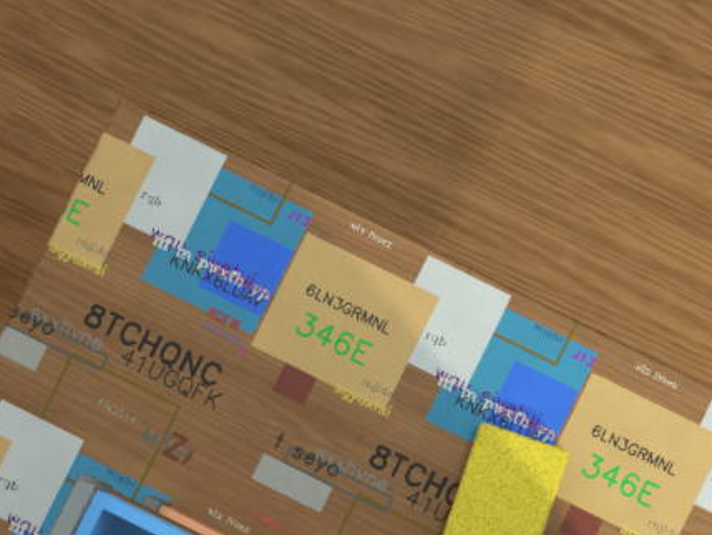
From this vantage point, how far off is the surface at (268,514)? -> 2.22 m
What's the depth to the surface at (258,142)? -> 2.96 m
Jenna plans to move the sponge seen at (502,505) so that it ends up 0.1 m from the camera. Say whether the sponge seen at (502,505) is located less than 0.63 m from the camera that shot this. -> no
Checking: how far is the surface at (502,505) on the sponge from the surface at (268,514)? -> 0.17 m
